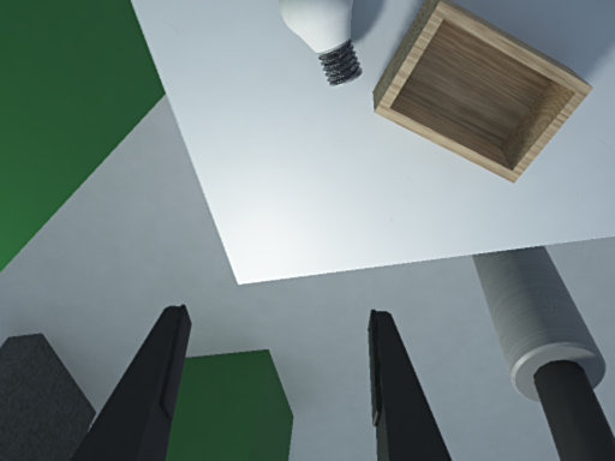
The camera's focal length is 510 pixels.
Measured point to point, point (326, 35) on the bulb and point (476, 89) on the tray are 0.125 m apart.
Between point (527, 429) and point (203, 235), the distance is 1.341 m.
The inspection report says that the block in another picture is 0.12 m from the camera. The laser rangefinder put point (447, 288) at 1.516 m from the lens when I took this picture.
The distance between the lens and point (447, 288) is 1.516 m.
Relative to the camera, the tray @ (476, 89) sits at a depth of 0.381 m.
